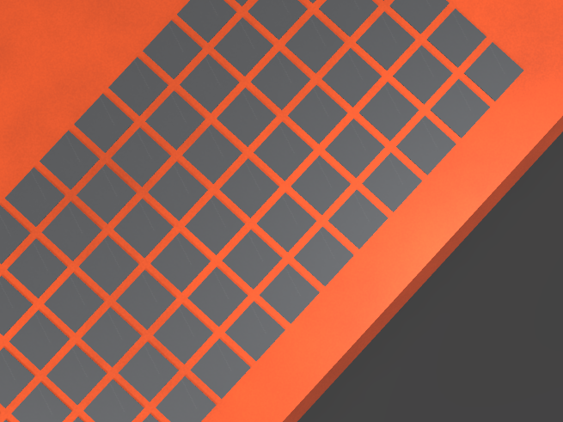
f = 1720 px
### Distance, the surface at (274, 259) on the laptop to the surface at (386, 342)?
Measured point to point, the surface at (274, 259) on the laptop and the surface at (386, 342) are 5.4 centimeters apart.

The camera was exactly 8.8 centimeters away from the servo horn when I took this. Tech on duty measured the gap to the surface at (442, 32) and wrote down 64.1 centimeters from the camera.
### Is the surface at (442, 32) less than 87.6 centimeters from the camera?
Yes

